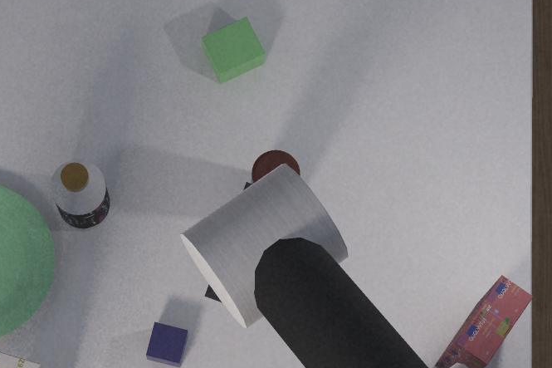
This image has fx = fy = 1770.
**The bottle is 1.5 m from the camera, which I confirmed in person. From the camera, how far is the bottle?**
1.5 m.

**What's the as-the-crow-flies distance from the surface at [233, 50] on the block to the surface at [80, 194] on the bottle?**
0.2 m.

